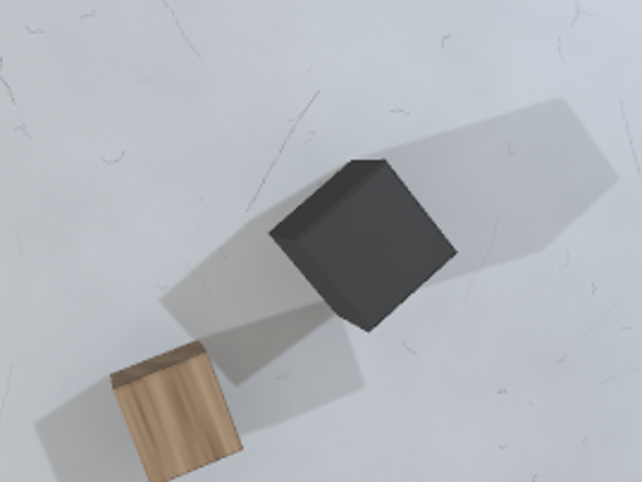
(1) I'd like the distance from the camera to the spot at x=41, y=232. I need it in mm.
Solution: Around 284 mm
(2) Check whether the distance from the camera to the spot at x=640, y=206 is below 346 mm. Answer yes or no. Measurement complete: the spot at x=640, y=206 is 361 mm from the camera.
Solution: No
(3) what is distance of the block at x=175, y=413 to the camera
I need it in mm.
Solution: Around 293 mm
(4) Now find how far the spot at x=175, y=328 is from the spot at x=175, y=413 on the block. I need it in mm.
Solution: Around 35 mm
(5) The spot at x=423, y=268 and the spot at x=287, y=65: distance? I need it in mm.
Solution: Around 87 mm
